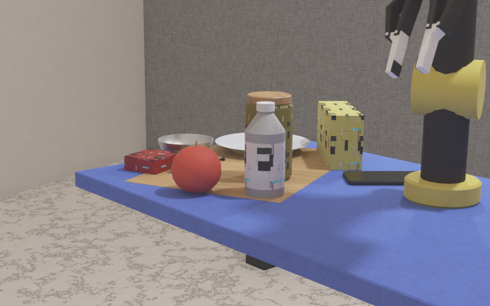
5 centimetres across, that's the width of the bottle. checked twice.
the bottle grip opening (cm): 5
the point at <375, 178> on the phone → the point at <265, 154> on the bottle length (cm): 18
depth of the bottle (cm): 92
